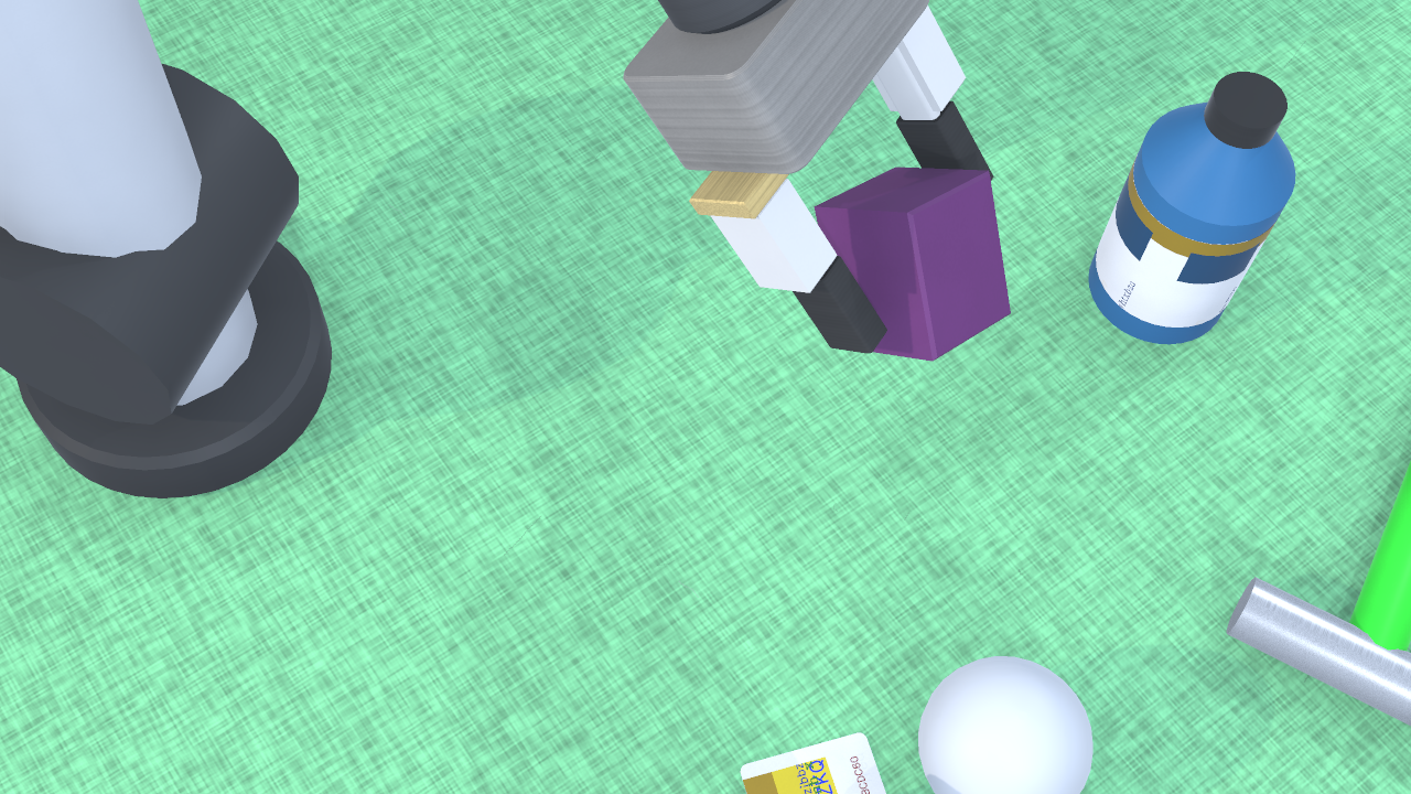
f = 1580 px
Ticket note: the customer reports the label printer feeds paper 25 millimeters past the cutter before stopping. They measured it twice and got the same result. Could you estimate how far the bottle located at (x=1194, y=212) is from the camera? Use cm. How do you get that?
True size ≈ 6.4 cm
Edges: (1131, 168), (1262, 243)
Size in the image = √((1262 - 1131)² + (243 - 168)²) = 151 px
Distance from the camera = focal length × true size / size in the image = 1580 × 6.4 / 151 = 67.0 cm
